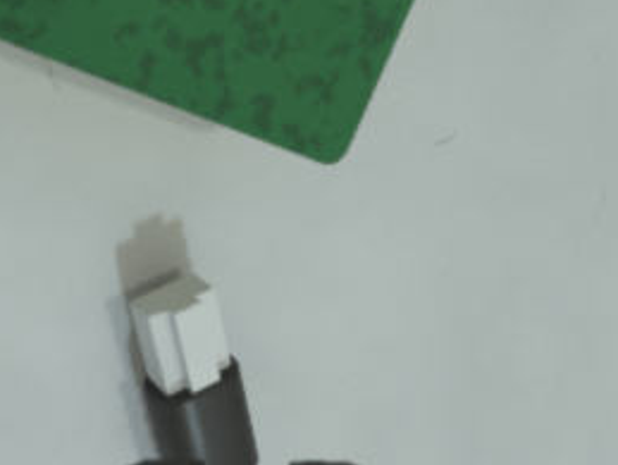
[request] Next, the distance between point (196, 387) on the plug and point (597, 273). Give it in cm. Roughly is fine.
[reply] 10 centimeters
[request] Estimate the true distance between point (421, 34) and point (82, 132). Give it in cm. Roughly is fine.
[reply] 6 centimeters
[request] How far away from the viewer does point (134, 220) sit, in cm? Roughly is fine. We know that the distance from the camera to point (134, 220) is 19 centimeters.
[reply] 19 centimeters
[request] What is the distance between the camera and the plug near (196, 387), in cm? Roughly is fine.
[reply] 19 centimeters
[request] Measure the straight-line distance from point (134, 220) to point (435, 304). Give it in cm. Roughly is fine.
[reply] 7 centimeters
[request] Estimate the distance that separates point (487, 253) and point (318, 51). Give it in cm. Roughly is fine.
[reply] 8 centimeters
